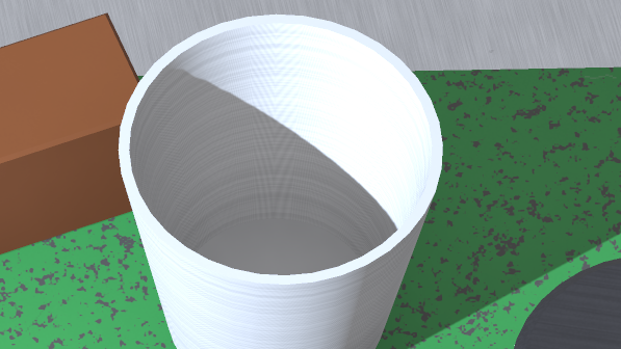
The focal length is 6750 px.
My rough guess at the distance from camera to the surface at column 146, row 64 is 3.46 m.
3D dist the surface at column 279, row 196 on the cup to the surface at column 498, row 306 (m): 0.07
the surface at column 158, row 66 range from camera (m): 1.87
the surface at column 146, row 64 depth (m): 2.96
